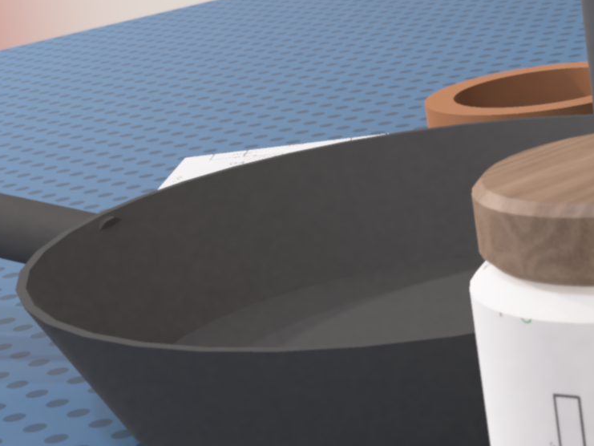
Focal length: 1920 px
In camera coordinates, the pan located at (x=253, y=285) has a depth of 64 cm.
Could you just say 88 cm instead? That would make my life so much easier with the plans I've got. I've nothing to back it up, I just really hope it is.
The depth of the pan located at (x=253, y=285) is 64 cm.
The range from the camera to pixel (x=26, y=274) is 56 cm.
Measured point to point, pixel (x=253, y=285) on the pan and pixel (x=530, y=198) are 31 cm apart.
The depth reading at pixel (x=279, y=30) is 128 cm.
